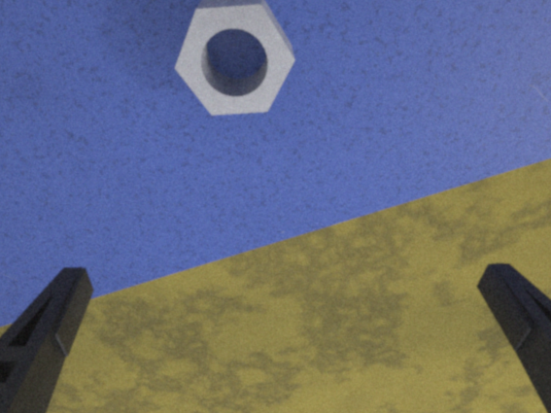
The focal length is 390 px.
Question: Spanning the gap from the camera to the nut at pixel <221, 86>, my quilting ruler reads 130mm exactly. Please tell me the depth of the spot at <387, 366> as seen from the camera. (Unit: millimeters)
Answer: 254

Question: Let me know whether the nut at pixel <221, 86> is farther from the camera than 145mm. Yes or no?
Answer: no

